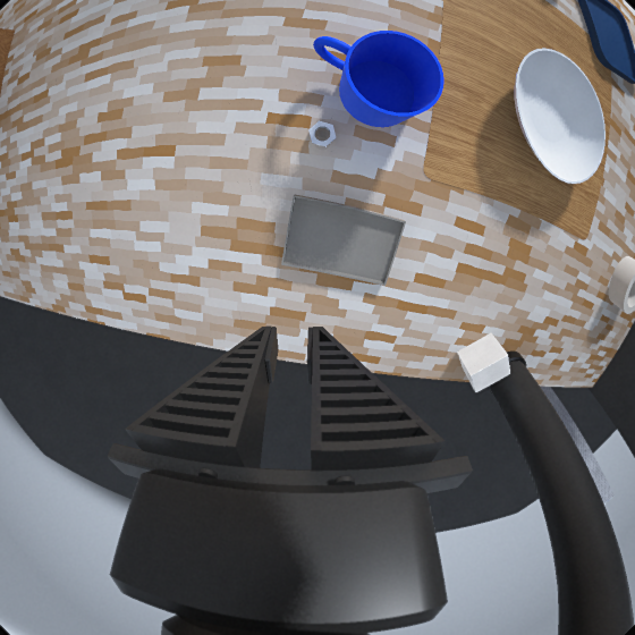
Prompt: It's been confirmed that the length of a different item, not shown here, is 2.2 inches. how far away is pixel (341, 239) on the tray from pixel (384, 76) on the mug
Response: Around 7.9 inches, point to point.

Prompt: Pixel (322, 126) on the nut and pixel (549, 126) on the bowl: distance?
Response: approx 12.1 inches

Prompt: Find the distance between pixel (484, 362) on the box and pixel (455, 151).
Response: Around 11.5 inches.

